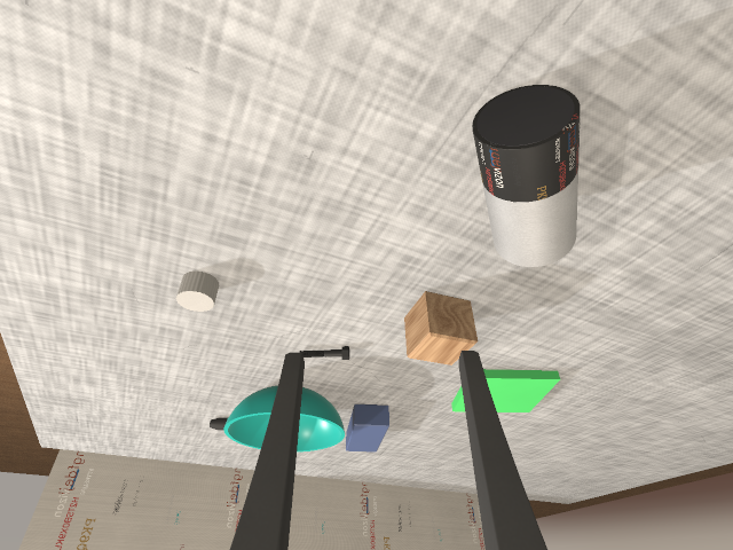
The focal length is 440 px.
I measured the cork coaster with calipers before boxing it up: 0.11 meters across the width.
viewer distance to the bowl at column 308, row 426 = 0.376 meters.
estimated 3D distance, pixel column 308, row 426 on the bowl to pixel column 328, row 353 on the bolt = 0.117 meters.
